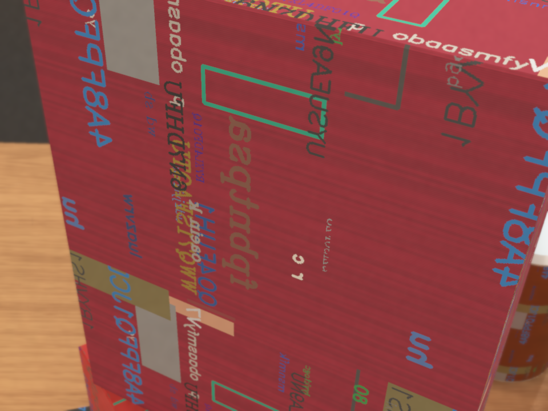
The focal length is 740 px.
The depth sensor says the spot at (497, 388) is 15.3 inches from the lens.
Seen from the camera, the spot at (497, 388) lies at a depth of 15.3 inches.
